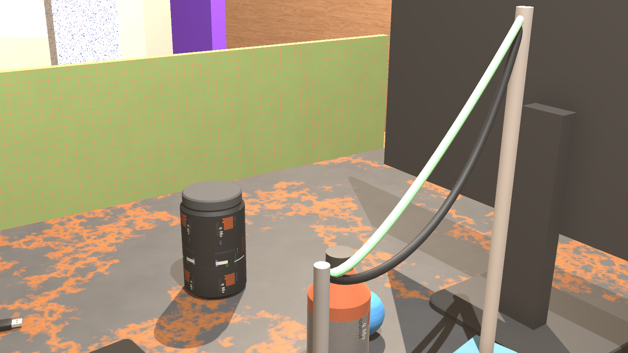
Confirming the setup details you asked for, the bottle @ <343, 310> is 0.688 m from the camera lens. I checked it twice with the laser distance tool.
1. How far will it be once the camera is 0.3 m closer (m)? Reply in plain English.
It works out to 0.388 m.
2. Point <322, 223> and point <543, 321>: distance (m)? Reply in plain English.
I get 0.427 m.
